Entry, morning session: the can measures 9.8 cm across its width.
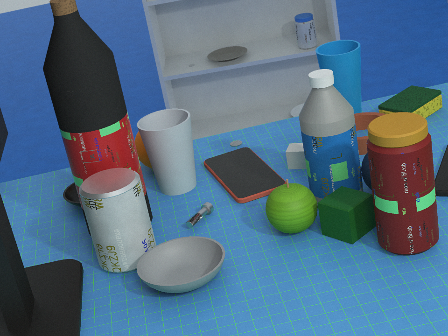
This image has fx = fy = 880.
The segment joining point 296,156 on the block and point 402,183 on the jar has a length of 40.6 cm.
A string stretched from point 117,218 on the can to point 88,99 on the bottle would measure 20.4 cm.
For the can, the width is 9.8 cm.
